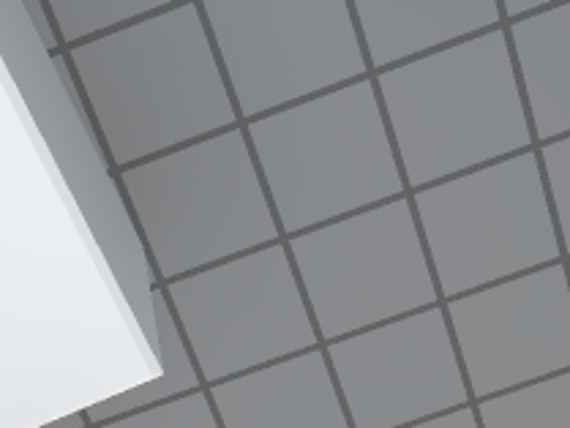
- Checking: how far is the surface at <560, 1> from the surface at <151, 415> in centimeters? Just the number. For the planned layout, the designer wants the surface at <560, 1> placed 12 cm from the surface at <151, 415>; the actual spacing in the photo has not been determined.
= 9.8
